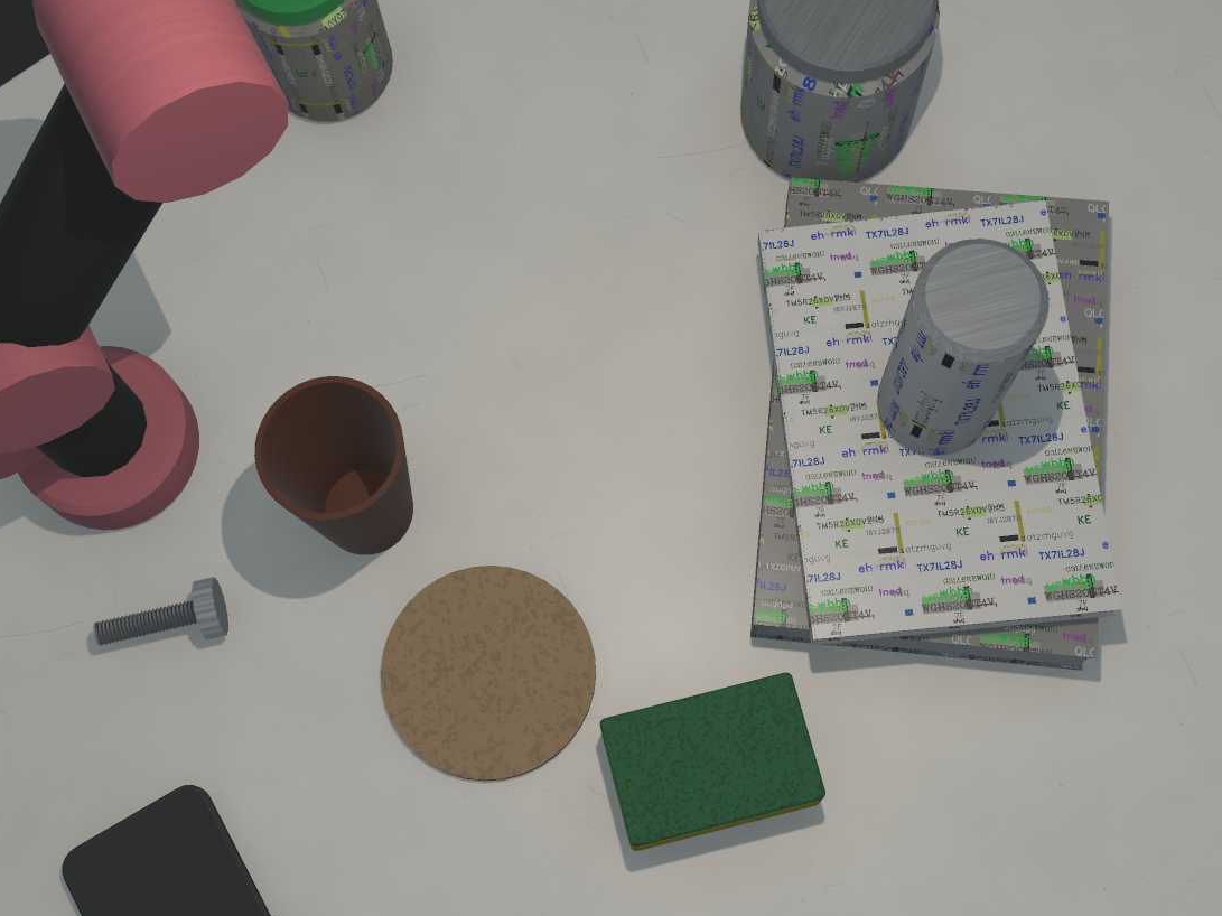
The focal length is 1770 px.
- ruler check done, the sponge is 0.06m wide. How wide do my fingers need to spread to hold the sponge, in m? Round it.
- 0.06m.
